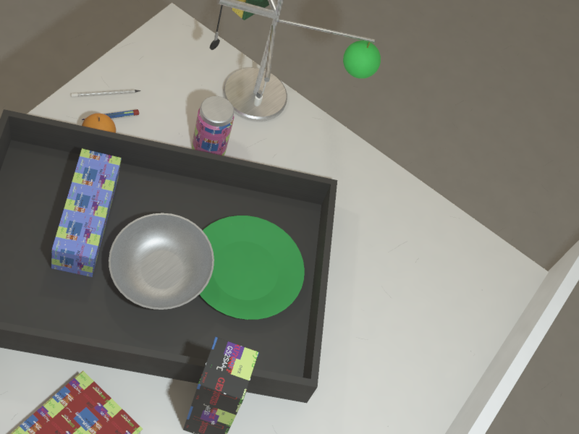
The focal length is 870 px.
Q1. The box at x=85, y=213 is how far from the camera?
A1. 1.45 metres

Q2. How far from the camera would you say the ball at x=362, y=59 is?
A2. 1.51 metres

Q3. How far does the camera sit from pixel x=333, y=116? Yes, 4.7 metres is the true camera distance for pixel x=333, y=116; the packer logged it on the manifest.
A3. 4.7 metres

